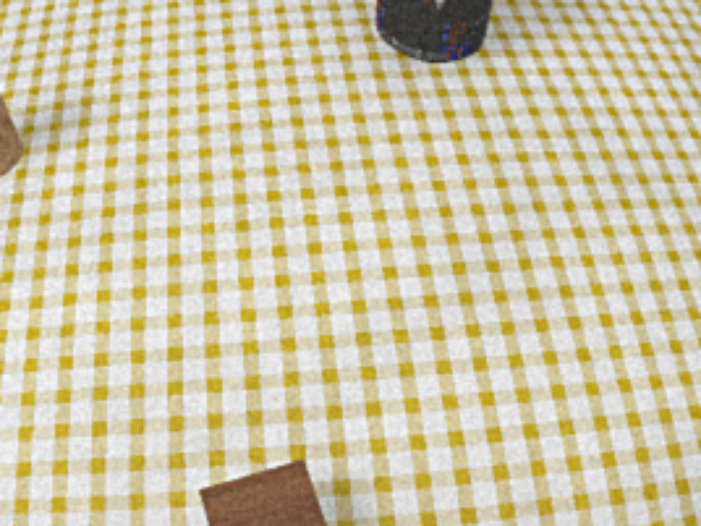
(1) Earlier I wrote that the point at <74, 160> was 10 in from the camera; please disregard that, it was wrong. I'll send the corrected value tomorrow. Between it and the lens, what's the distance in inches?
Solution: 12.1 in.
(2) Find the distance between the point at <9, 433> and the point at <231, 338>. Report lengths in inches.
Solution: About 3.3 in, straight-line.
